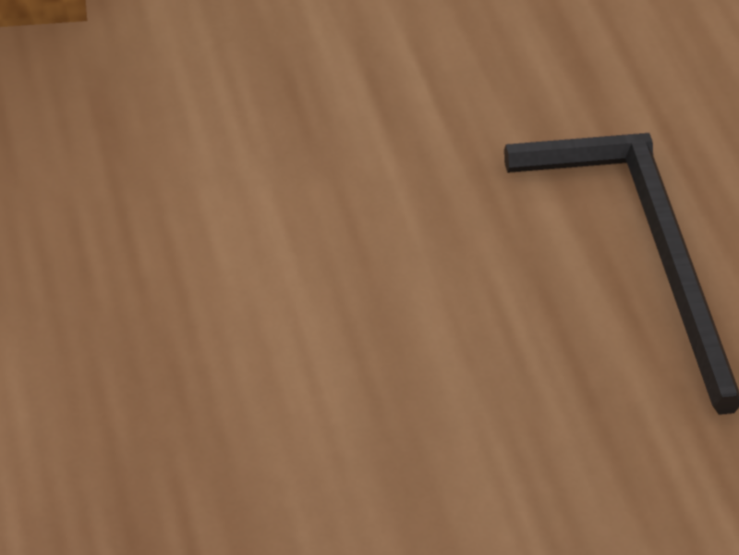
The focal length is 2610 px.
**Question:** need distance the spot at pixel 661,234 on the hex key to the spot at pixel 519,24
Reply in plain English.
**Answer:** 6.5 cm

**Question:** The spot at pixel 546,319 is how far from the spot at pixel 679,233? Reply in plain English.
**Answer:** Just about 2.7 cm.

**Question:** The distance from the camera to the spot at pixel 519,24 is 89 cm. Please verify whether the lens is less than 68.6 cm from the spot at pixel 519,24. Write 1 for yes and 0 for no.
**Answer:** 0

